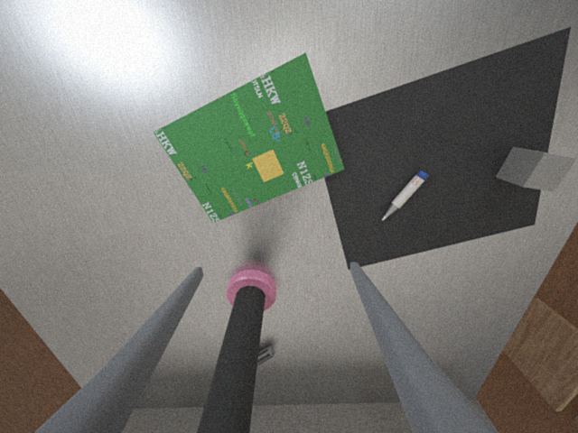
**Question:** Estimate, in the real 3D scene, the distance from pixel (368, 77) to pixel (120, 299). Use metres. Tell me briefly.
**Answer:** About 0.56 metres, straight-line.

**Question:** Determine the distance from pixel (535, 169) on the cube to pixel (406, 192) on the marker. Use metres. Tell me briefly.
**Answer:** Looks like 0.144 metres.

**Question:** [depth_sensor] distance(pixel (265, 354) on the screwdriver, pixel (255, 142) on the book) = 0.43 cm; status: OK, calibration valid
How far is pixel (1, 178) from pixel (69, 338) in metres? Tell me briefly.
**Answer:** roughly 0.361 metres

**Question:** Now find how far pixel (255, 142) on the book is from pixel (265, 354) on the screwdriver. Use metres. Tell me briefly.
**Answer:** I think there's been a mix-up: it looks like 0.435 metres, not 0.43 cm.

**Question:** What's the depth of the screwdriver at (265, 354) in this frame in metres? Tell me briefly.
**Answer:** Around 0.483 metres.

